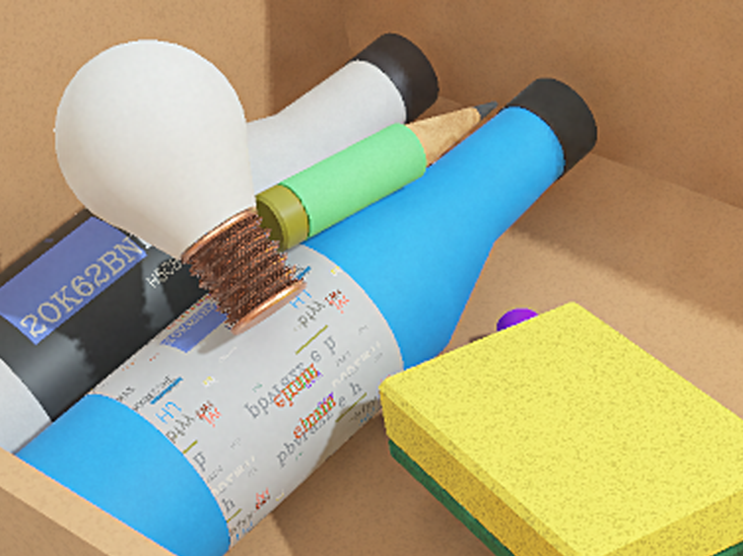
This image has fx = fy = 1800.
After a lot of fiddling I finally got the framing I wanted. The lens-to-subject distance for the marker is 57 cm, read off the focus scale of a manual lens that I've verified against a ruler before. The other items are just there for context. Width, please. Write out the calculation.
Distance from the camera ≈ 57.0 cm (as stated)
Opposite edges: (365, 139), (392, 192)
Apparent size = sqrt((392 - 365)^2 + (192 - 139)^2) = 59 px
Real size = distance from the camera * apparent size / focal length = 57.0 * 59 / 1800 = 1.9 cm
